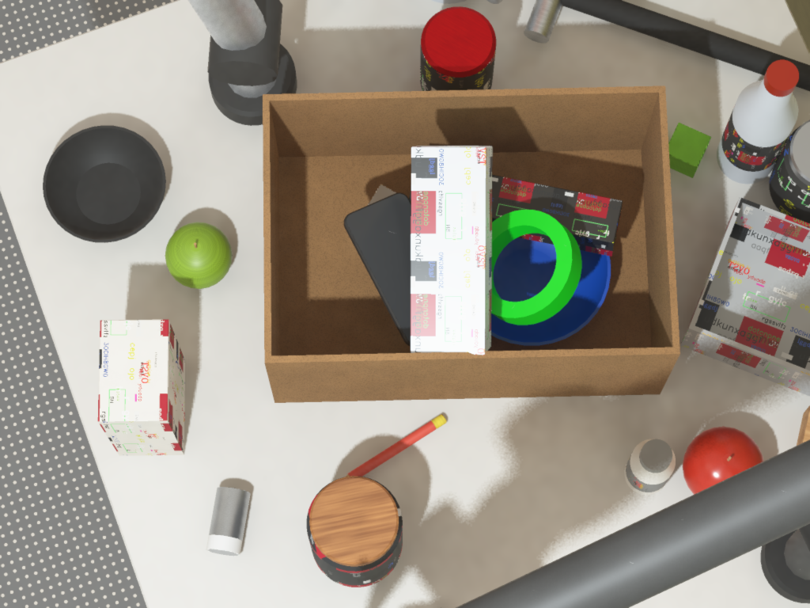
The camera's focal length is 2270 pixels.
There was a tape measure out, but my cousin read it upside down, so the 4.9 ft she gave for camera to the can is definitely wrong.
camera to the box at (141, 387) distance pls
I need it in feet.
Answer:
roughly 6.8 ft
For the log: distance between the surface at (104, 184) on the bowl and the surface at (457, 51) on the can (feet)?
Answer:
roughly 1.3 ft
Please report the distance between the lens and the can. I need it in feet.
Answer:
roughly 7.3 ft
